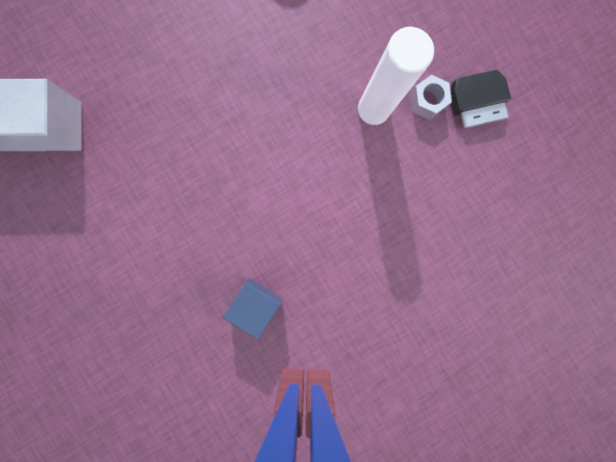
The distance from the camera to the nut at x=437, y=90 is 0.194 metres.
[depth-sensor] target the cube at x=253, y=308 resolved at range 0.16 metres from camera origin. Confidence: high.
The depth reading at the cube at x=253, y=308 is 0.16 metres.
